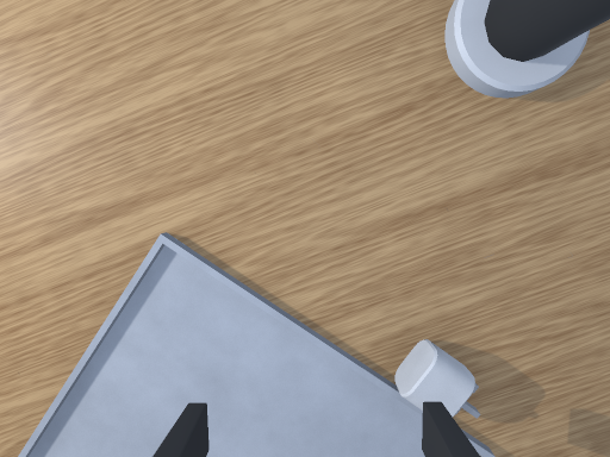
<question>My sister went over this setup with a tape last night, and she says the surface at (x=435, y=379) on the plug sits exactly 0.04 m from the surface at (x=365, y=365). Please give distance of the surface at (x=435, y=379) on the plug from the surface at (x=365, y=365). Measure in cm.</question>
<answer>4 cm</answer>
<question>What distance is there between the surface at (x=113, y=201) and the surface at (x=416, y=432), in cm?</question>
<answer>21.5 cm</answer>
